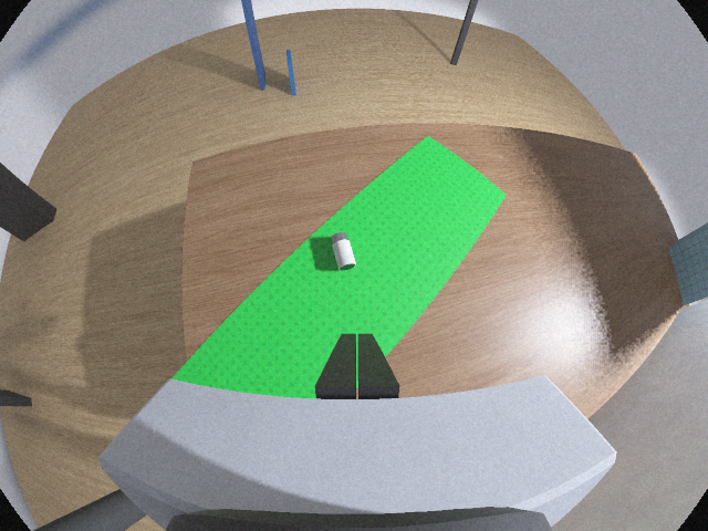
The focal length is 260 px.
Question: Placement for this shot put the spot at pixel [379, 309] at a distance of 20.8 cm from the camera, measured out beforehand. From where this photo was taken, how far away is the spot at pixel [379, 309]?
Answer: That's given as 20.8 cm.

